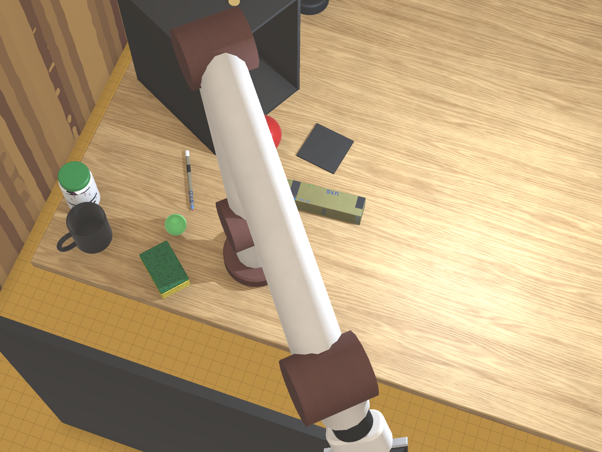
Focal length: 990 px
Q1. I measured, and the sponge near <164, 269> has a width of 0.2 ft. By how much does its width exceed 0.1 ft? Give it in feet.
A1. 0.1

